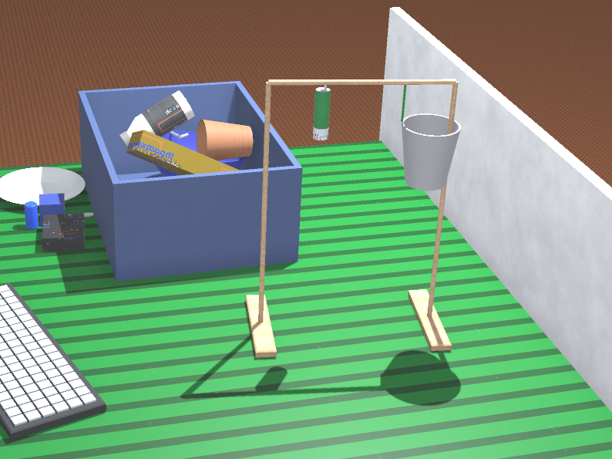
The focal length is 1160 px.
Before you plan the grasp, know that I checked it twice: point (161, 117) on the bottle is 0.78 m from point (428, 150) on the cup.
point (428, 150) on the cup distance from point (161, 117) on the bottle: 0.78 m.
